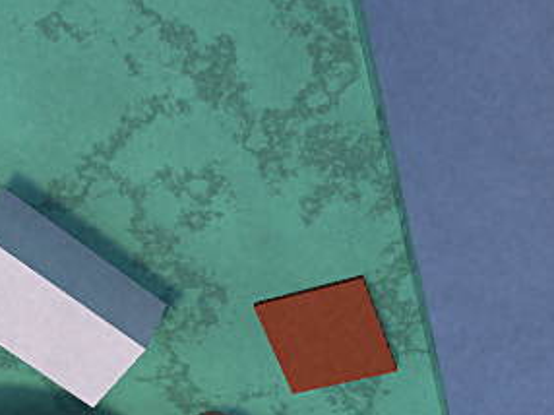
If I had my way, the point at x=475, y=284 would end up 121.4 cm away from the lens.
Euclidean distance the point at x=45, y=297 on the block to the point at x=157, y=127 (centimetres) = 8.8
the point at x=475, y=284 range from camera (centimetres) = 116.4
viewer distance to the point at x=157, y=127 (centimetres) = 33.5
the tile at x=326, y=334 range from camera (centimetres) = 36.4
